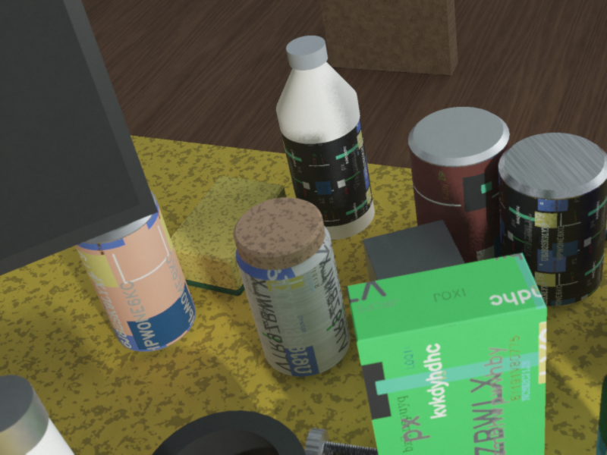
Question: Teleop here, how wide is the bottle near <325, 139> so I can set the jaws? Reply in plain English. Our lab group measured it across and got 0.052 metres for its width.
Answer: It's 0.052 metres.

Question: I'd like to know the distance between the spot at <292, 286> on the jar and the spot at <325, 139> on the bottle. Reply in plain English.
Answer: It comes to 0.125 metres.

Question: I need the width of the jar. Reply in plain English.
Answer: 0.051 metres wide.

